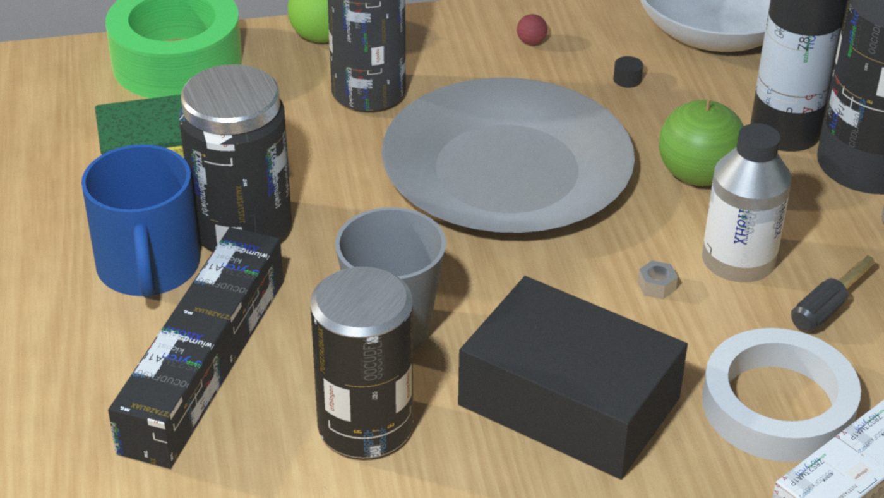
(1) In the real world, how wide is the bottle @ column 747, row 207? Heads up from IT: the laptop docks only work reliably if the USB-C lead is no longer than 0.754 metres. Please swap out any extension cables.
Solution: Approx. 0.055 metres.
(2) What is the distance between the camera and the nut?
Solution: Approx. 1.239 metres.
